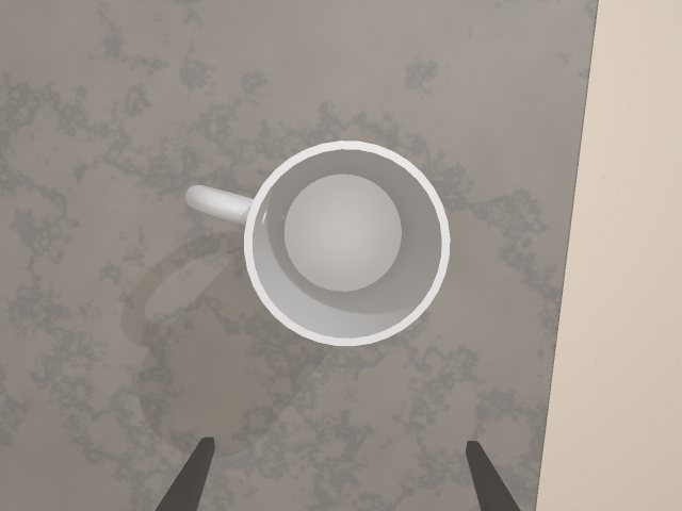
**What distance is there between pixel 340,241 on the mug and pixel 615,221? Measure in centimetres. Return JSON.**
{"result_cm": 105.1}

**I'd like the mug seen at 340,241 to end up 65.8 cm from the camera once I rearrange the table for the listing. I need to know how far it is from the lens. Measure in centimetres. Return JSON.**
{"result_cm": 27.2}

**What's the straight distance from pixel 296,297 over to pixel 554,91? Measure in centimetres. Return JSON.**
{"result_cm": 19.5}

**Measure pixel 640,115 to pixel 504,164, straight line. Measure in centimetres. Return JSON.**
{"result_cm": 103.5}

